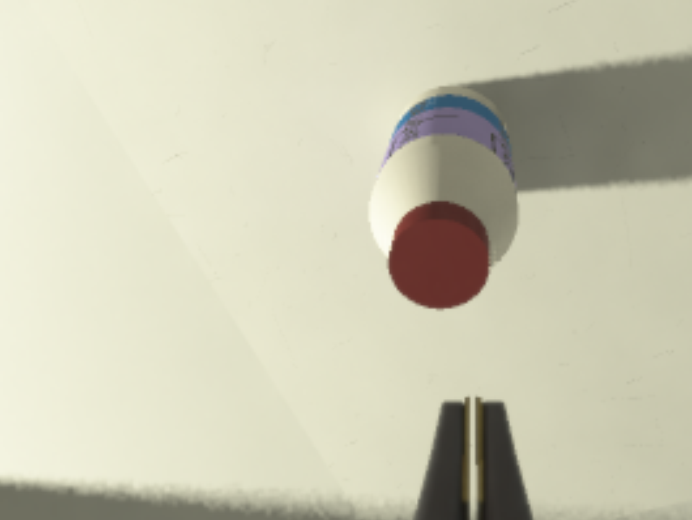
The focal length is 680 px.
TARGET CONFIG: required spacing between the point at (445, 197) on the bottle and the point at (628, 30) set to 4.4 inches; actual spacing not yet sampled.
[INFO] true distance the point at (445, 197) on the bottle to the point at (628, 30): 4.9 inches
